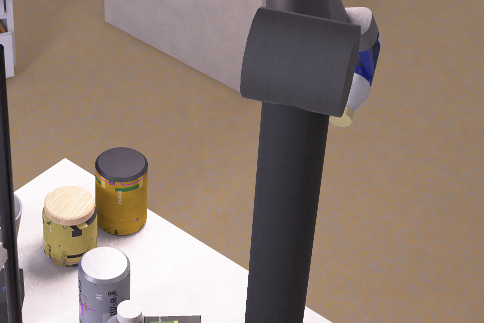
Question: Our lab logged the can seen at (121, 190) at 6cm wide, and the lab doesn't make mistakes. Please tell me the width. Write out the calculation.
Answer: True size = 6.0 cm (as stated)
There's nothing to calculate: the width is 6.0 cm.
